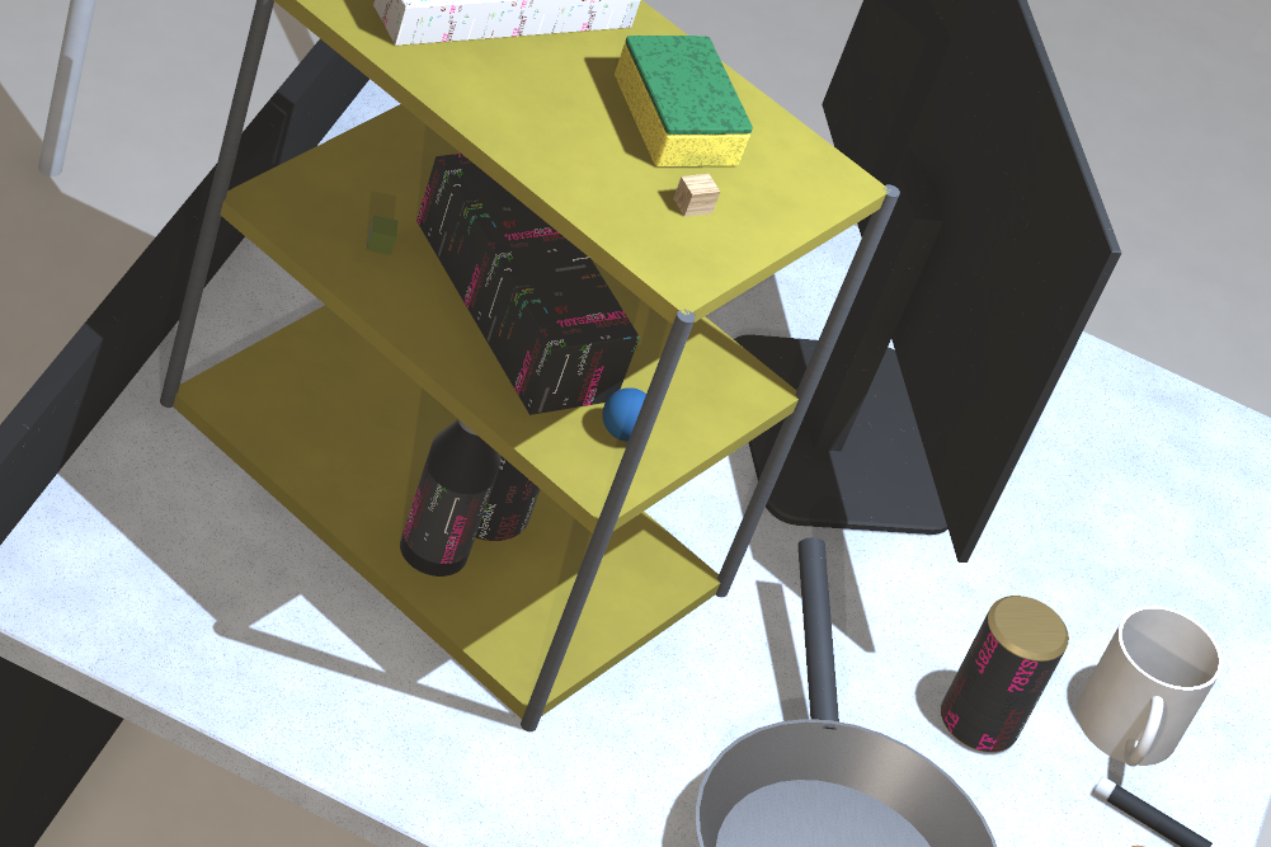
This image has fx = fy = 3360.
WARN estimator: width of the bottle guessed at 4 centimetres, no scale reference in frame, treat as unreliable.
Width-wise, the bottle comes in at 5 centimetres.
